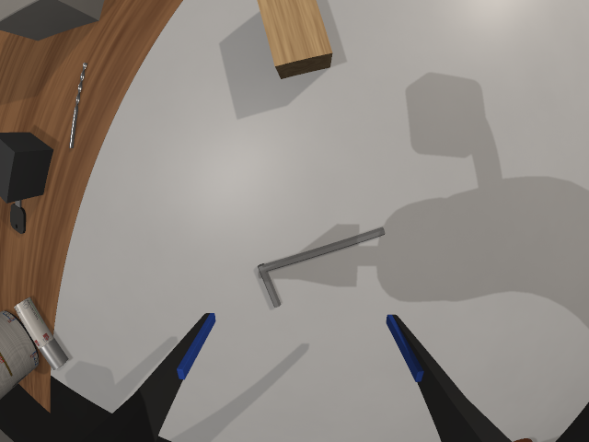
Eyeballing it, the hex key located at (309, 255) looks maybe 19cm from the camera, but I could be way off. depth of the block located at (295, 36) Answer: Roughly 11.8cm from the viewpoint.
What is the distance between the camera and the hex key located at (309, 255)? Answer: Approximately 16.2cm.
